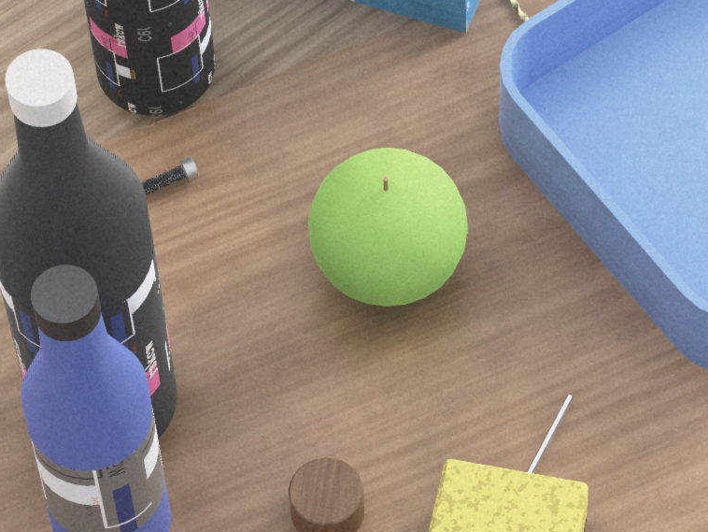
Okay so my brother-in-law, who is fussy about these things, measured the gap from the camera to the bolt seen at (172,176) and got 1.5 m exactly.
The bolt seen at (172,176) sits 1.5 m from the camera.
